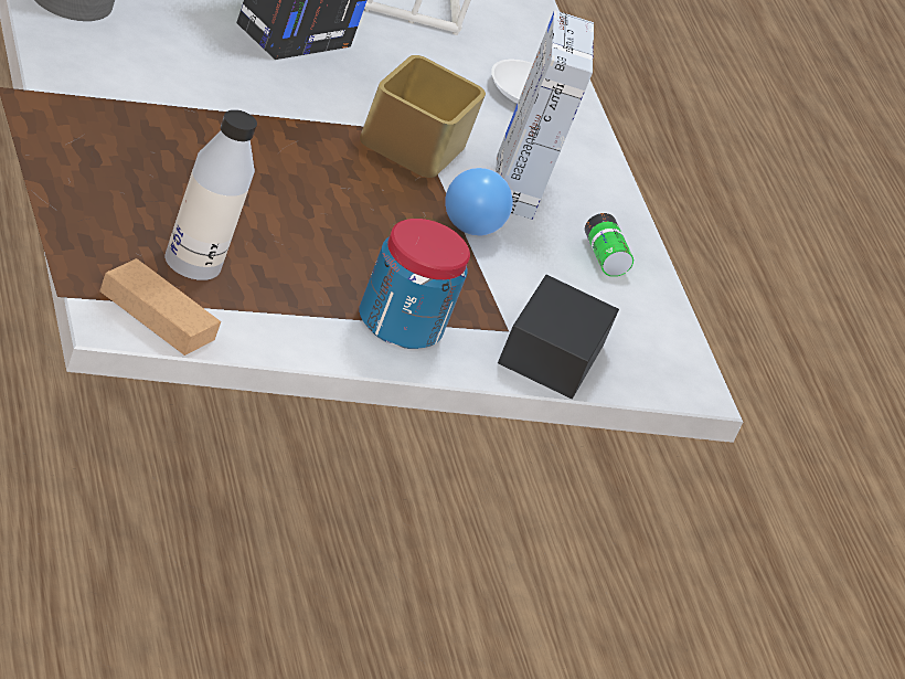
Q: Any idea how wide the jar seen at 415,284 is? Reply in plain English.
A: Width-wise, the jar seen at 415,284 comes in at 0.08 metres.
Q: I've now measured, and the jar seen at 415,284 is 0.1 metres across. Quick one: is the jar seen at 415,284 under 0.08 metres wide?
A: No.
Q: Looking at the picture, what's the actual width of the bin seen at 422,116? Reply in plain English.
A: The width of the bin seen at 422,116 is 0.13 metres.
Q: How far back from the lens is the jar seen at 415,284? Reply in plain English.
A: The camera is separated from the jar seen at 415,284 by 3.35 metres.
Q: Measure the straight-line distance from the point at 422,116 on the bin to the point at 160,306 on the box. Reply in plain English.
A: The point at 422,116 on the bin and the point at 160,306 on the box are 0.54 metres apart.
